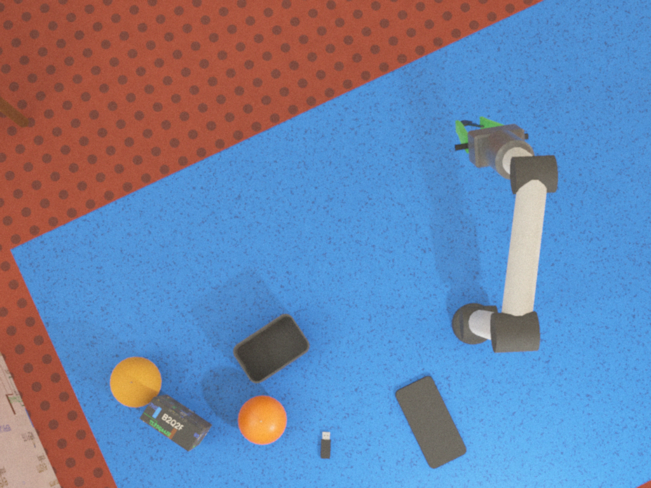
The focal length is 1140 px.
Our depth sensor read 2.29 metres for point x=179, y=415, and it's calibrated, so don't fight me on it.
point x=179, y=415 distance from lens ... 2.29 metres
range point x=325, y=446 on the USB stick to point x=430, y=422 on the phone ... 0.23 metres
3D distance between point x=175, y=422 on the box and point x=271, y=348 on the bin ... 0.31 metres
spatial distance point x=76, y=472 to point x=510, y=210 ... 1.87 metres
